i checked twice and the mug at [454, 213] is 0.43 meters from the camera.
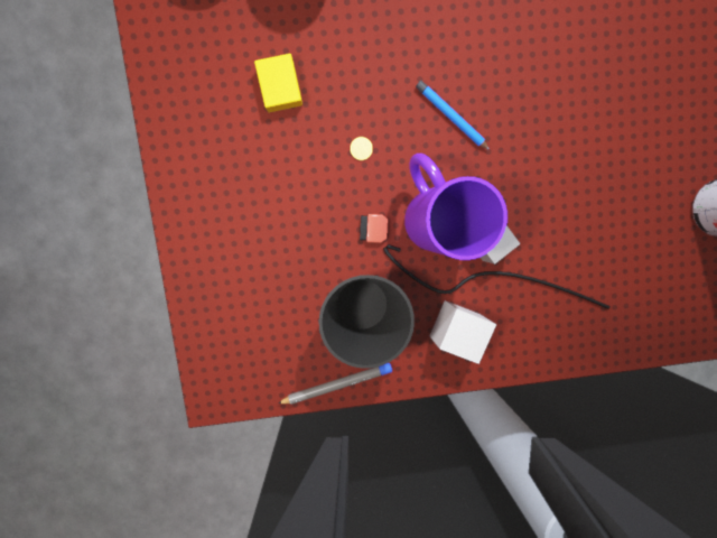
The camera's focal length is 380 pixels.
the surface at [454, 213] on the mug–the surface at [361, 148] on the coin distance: 0.128 meters
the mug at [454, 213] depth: 0.43 meters
